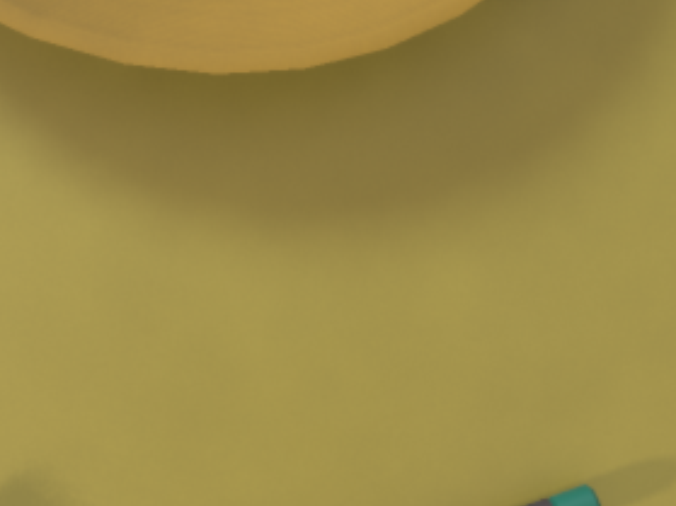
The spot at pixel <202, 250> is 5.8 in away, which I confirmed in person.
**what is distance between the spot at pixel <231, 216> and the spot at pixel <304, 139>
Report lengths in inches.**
0.7 in

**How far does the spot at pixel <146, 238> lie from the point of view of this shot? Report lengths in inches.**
5.8 in

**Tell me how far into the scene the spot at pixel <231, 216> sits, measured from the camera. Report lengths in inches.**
5.8 in

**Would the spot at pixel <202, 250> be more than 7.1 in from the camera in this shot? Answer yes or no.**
no

